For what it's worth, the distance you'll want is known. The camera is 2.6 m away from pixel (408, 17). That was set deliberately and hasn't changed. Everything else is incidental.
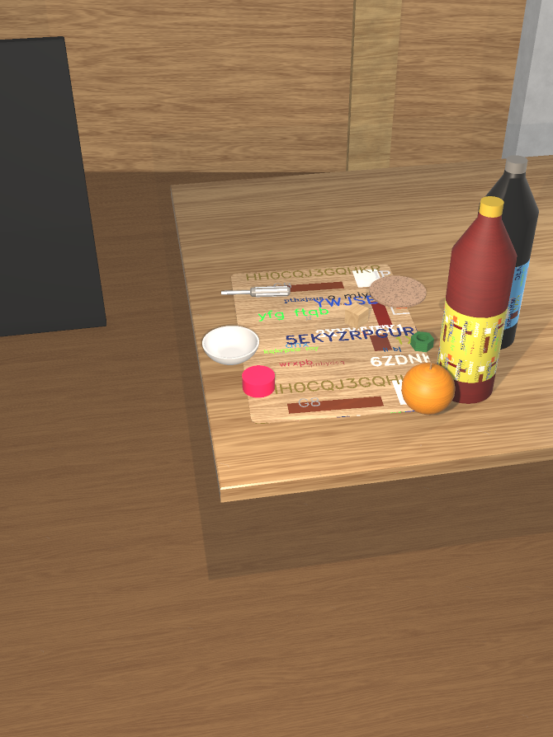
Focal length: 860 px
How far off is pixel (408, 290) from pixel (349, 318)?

0.109 m

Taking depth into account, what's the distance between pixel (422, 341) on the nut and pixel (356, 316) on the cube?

0.085 m

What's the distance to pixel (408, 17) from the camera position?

2.6 m

